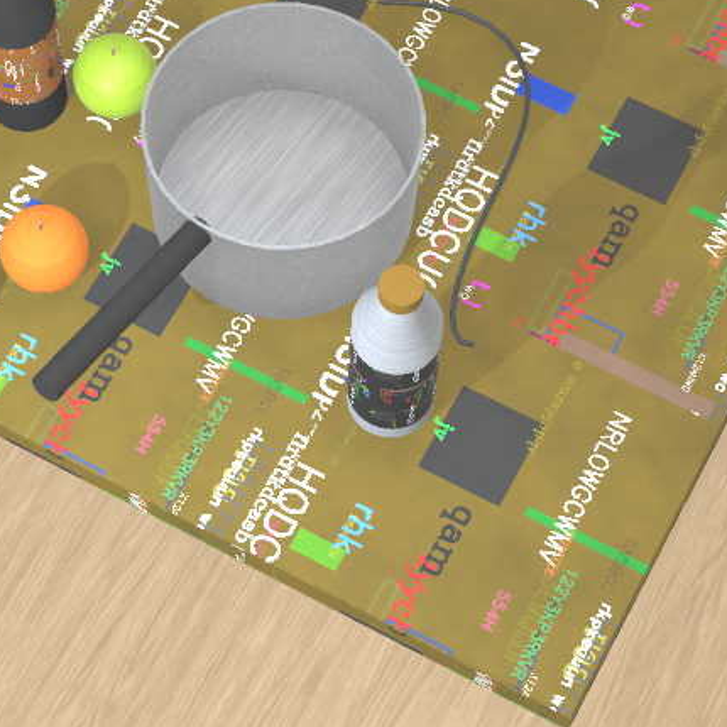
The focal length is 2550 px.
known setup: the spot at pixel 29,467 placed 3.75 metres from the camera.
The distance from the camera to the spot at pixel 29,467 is 3.75 metres.
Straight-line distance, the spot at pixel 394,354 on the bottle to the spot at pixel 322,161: 0.35 metres.
